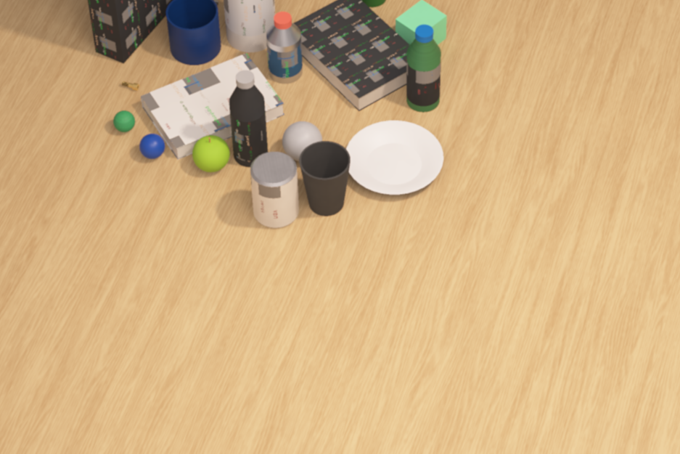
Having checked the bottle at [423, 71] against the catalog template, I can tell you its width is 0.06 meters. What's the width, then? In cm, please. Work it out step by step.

Real size ≈ 6.0 cm (from the question)
So the width is 6.0 cm.
